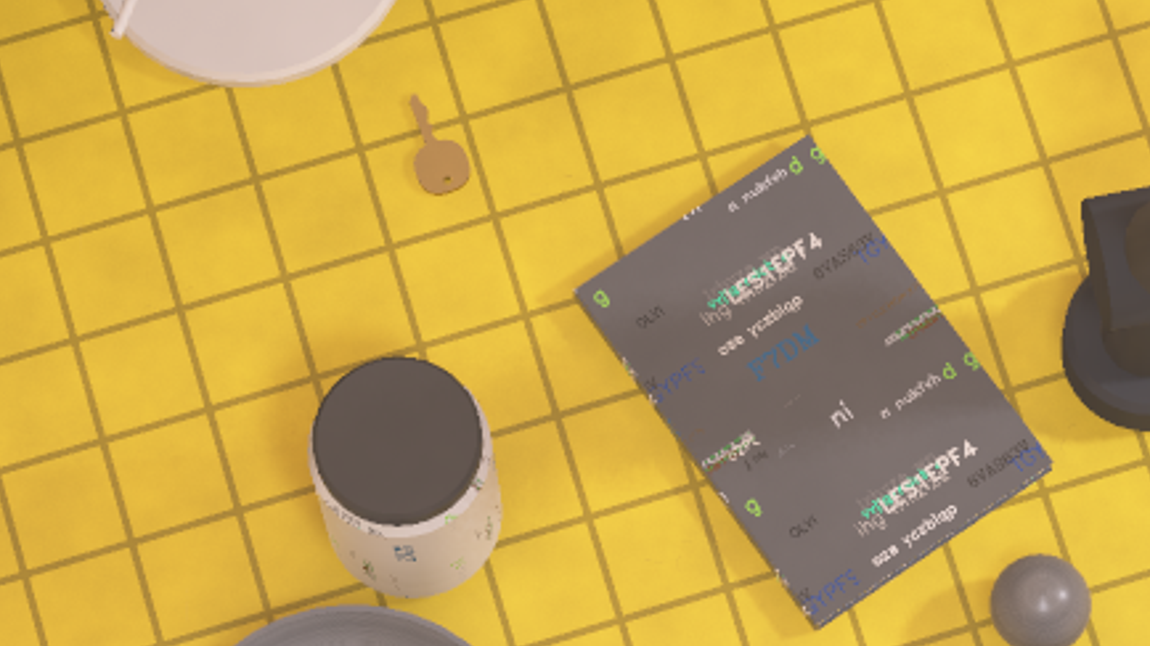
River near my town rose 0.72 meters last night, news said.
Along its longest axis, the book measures 0.2 meters.
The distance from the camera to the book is 2.5 meters.
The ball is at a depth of 2.4 meters.
